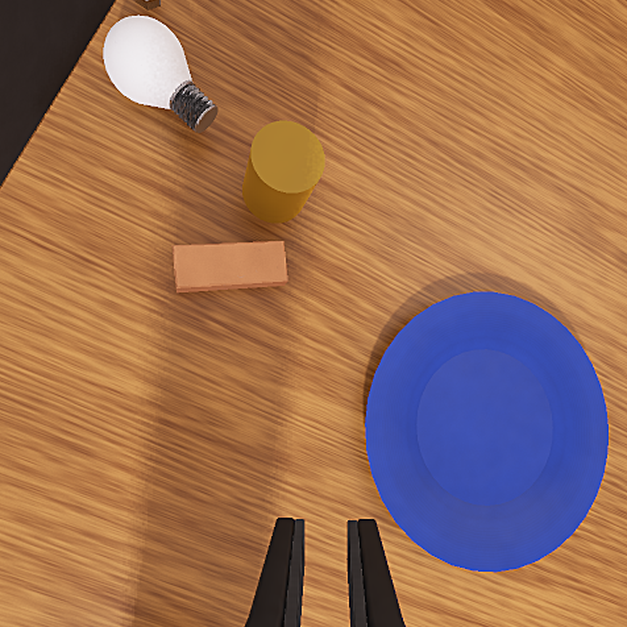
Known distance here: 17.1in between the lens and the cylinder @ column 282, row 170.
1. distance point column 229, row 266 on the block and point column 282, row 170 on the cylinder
4.1in
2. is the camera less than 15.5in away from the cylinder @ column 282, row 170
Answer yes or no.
no
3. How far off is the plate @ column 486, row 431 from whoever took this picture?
20.9in
